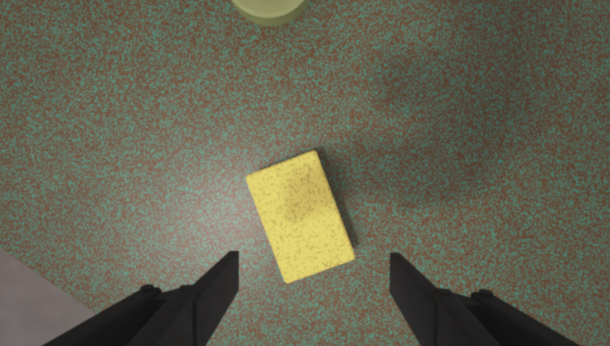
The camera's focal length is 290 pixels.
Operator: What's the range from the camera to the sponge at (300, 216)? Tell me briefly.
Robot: Maybe 10.7 inches.
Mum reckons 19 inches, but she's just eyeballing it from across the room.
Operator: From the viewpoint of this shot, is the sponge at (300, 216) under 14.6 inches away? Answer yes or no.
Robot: Yes
